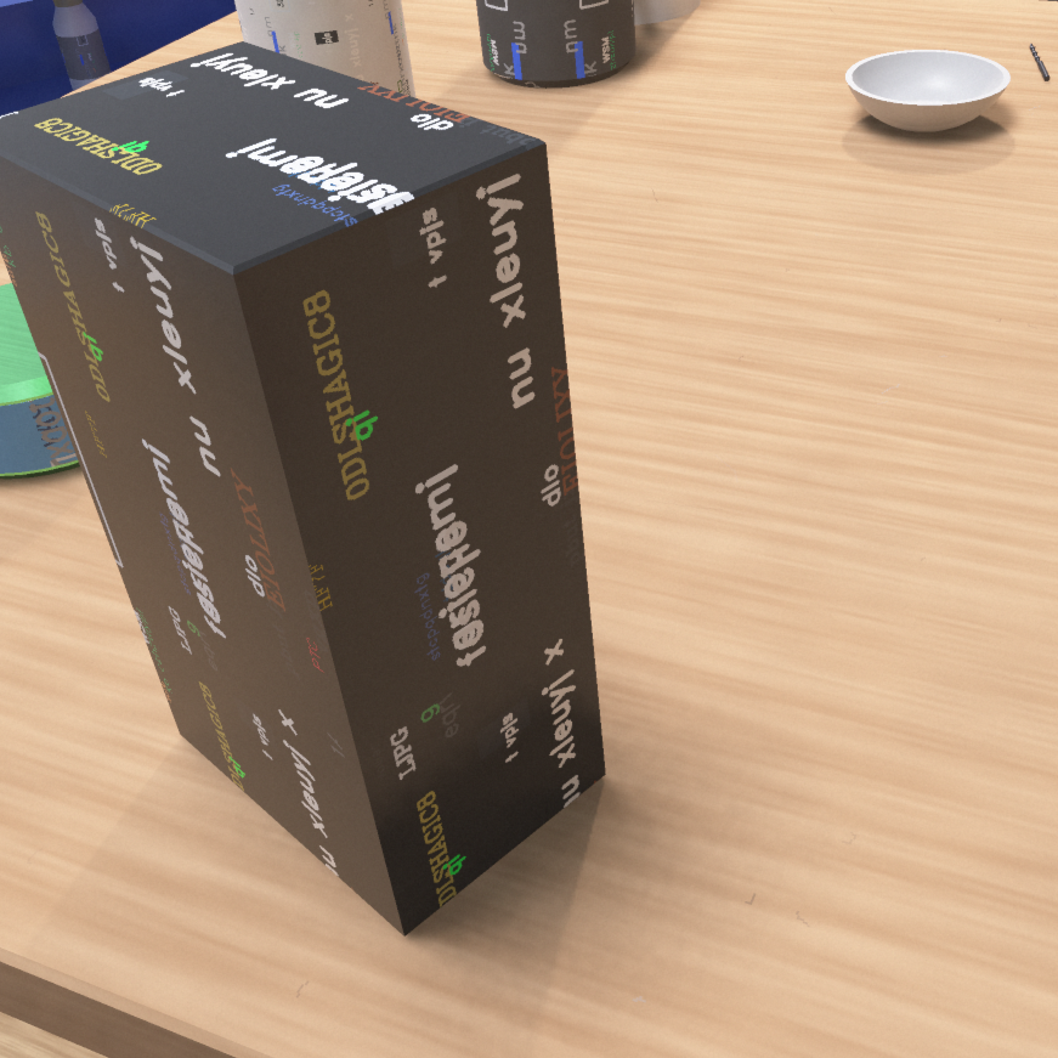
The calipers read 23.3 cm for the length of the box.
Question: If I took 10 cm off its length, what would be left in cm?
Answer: 13.3 cm

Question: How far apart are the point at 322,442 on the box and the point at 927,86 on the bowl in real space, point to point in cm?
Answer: 68.3 cm

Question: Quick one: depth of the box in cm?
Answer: 27.9 cm

